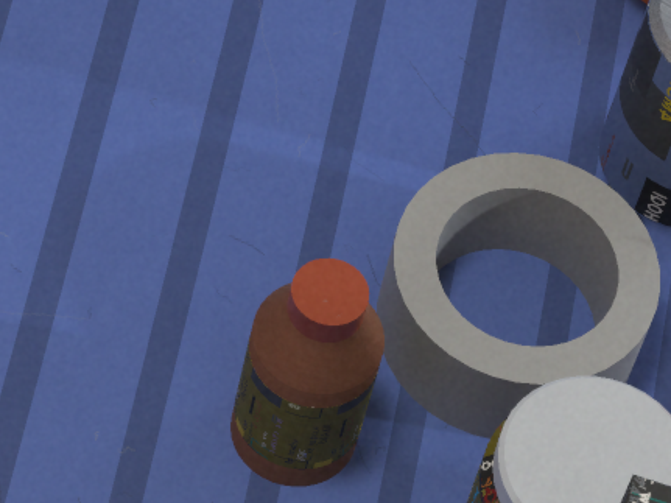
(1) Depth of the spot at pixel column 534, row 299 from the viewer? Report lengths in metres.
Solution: 1.47
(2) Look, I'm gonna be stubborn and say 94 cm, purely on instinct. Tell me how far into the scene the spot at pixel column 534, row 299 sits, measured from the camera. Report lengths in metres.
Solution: 1.47
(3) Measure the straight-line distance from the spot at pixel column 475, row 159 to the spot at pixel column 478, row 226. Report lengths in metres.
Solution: 0.03
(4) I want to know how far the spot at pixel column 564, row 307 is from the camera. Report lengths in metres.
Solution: 1.47
